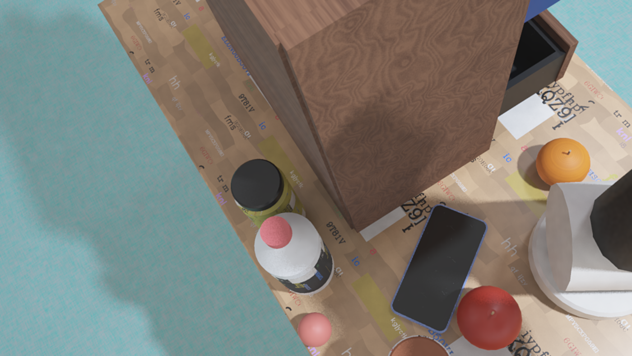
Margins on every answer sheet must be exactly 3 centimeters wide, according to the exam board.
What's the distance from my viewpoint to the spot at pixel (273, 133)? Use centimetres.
approximately 81.4 centimeters
